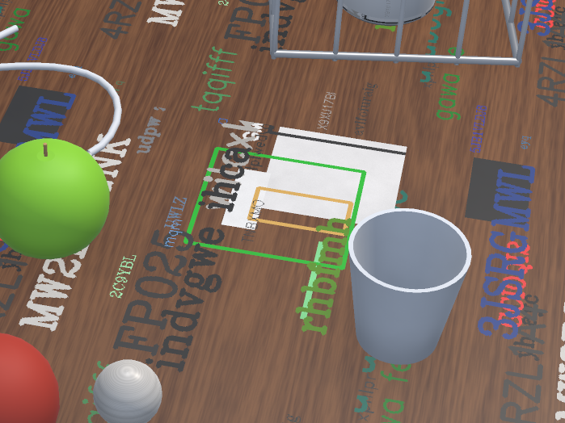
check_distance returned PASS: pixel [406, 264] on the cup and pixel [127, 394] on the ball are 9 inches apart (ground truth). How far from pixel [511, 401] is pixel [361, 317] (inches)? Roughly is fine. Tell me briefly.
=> The Euclidean distance from pixel [361, 317] to pixel [511, 401] measures 5 inches.
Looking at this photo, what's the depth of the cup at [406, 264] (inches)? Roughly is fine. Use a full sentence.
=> The distance from the camera to the cup at [406, 264] is 45 inches.
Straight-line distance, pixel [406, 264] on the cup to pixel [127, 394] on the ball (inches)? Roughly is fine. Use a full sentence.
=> The direct distance between pixel [406, 264] on the cup and pixel [127, 394] on the ball works out to 9 inches.
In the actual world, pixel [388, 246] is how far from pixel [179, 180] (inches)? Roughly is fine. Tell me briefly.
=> Between pixel [388, 246] and pixel [179, 180], the distance is 8 inches.
